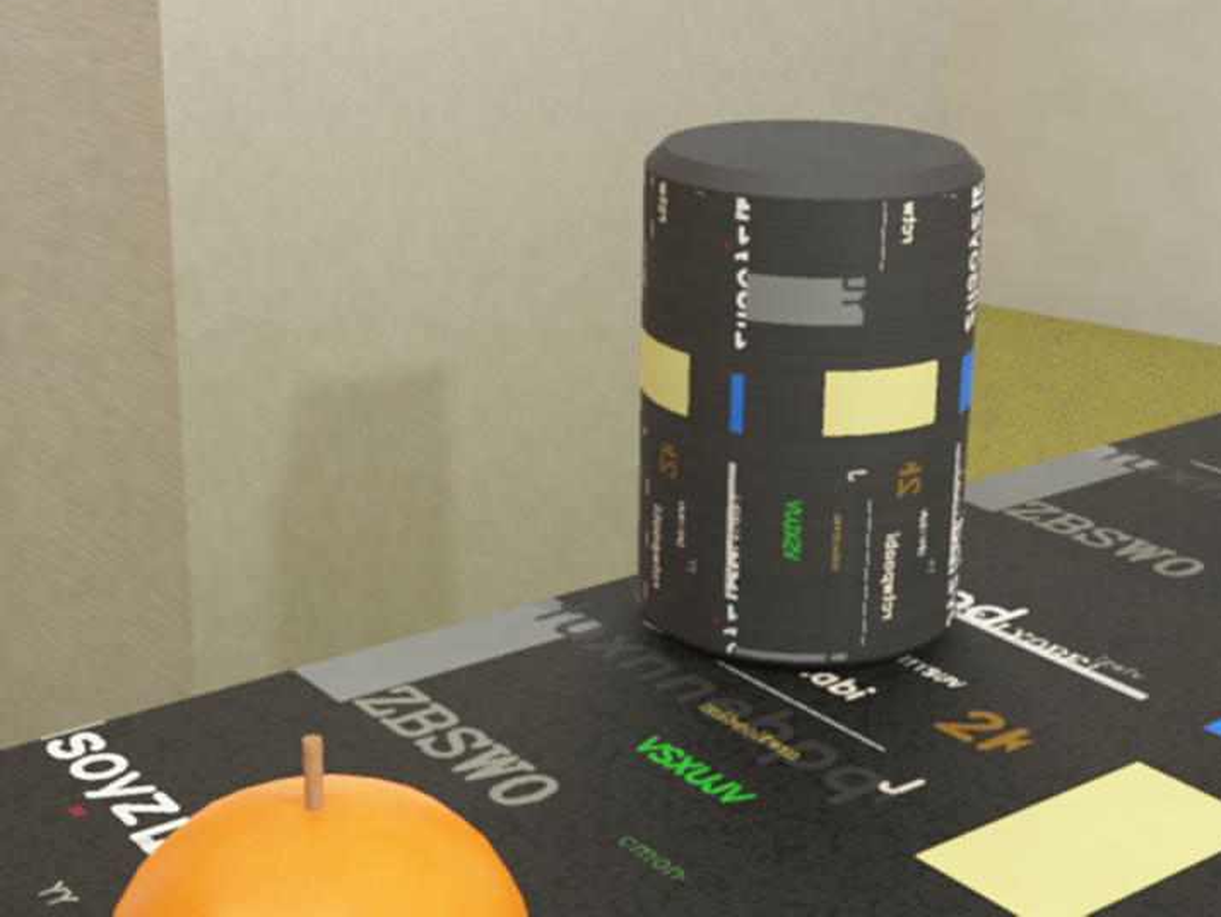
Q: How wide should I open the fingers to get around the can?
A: 7.2 centimeters
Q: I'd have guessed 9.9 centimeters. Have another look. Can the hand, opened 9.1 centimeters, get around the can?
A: yep
